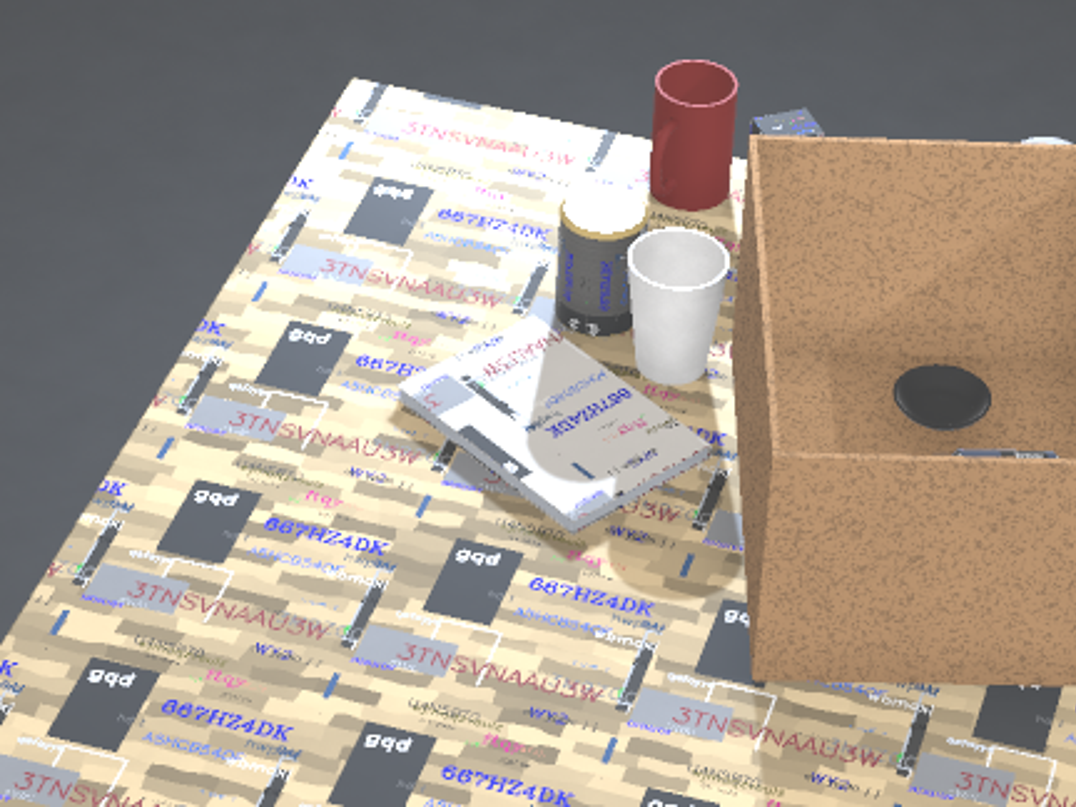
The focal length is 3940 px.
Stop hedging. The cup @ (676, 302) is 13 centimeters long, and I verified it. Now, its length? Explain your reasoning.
Physical size = 13.0 cm, as given
There's nothing to calculate: the length is 13.0 cm.
